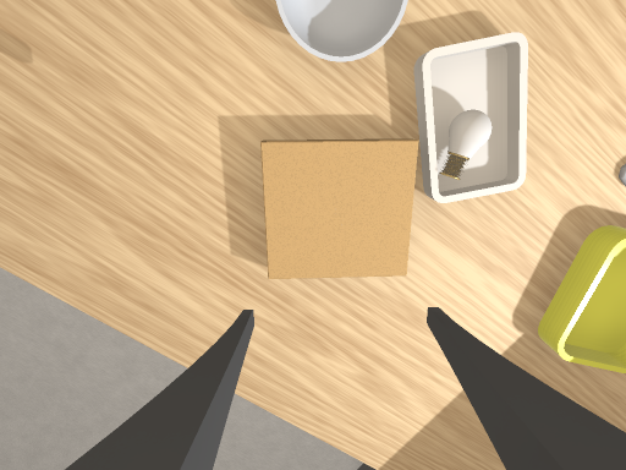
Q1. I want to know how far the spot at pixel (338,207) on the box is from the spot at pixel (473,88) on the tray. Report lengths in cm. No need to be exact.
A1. 13 centimeters

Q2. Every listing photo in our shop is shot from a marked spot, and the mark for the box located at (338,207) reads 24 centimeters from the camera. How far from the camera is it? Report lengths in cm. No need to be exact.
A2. 24 centimeters

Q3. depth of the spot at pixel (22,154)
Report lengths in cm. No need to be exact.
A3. 24 centimeters

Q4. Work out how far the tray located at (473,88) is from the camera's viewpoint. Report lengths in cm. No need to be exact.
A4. 24 centimeters

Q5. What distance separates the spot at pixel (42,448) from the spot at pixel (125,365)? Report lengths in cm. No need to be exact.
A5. 53 centimeters

